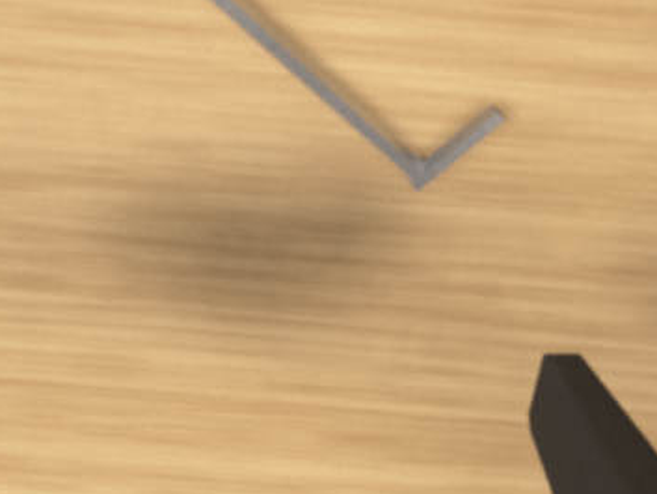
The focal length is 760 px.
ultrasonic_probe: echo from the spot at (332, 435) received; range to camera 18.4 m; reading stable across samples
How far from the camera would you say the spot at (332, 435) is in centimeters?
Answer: About 18.4 cm, going by the photo. Is 18.4 m a typo?
